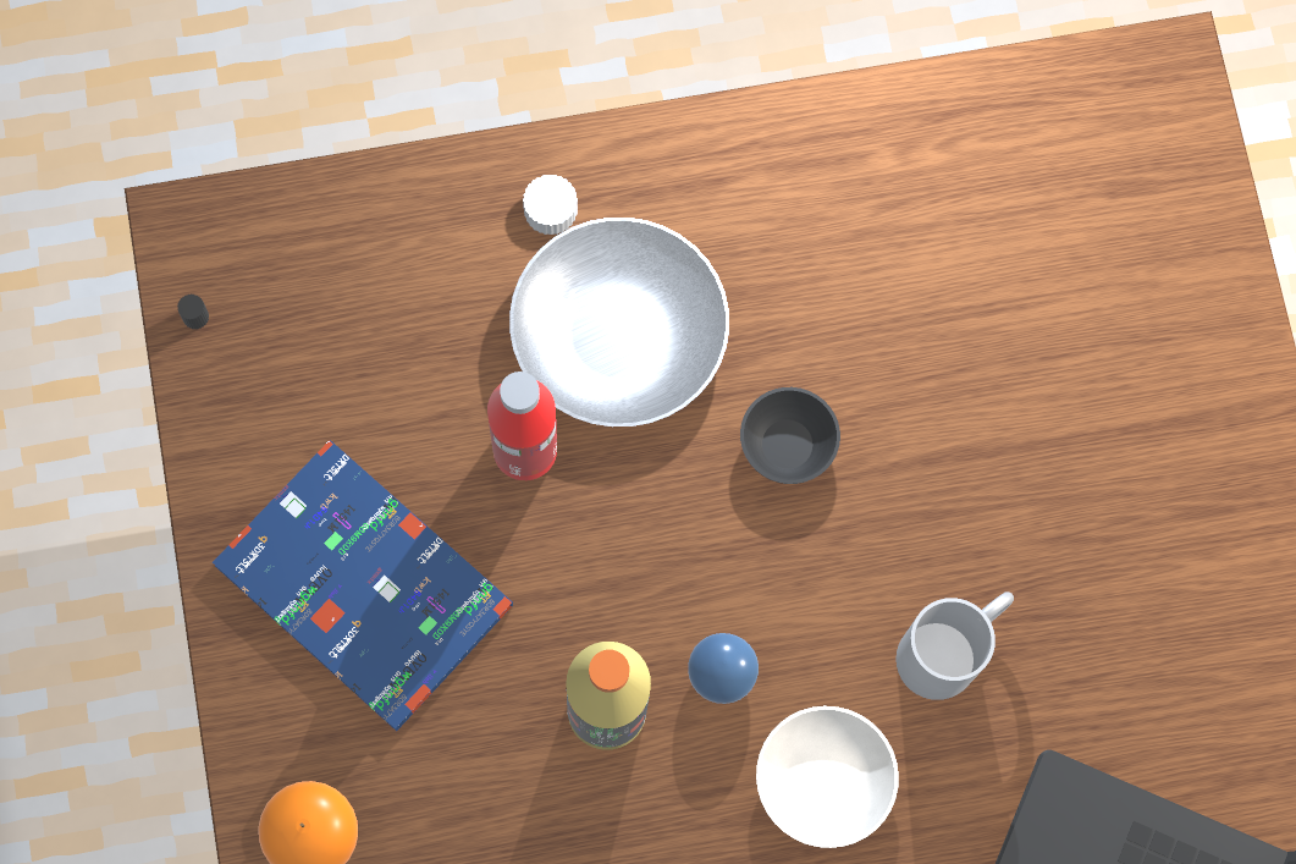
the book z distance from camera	1.96 m
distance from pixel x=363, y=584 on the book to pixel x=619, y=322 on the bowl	0.31 m
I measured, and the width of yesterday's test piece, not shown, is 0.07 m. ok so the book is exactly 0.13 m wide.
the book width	0.13 m
